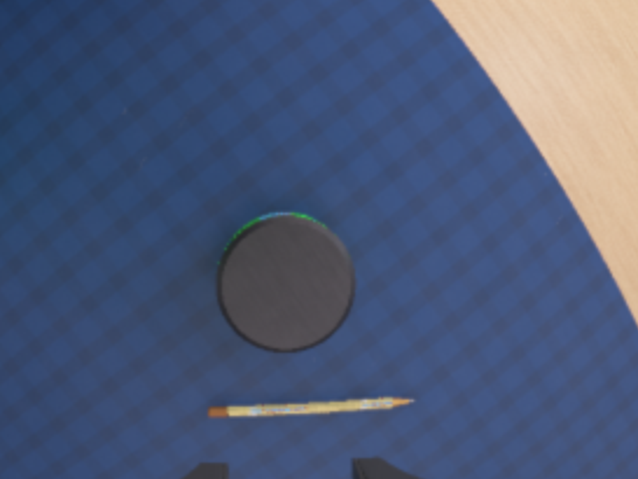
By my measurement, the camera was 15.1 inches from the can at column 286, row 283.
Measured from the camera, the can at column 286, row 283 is 15.1 inches away.
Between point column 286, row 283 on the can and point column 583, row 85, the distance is 50 inches.
